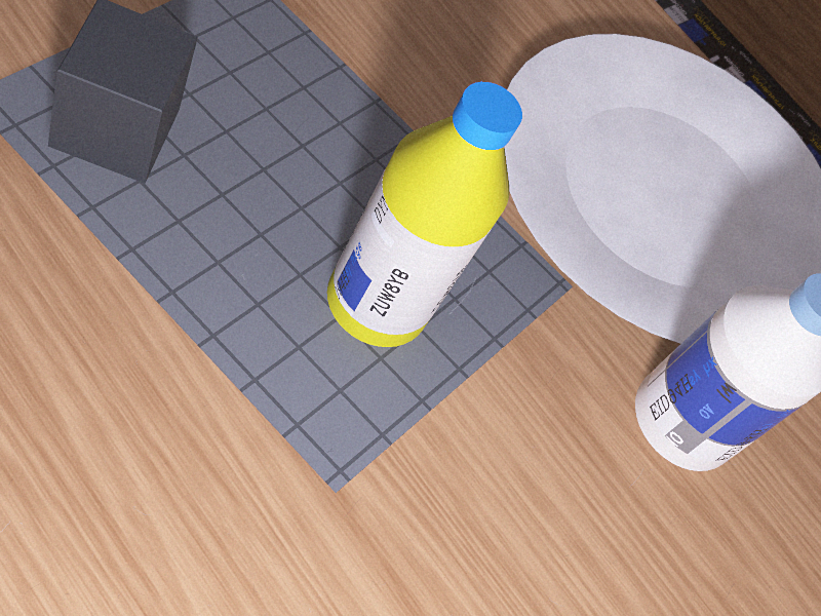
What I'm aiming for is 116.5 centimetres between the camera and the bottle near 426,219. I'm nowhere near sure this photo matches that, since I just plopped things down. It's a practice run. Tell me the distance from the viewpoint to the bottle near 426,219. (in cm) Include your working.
Actual size: about 6.1 cm
Endpoints: (376, 185), (483, 240)
Apparent size = sqrt((483 - 376)^2 + (240 - 185)^2) = 120 px
Focal length: about 1170 px
Depth = focal length * actual size / apparent size = 1170 * 6.1 / 120 = 59.5 cm
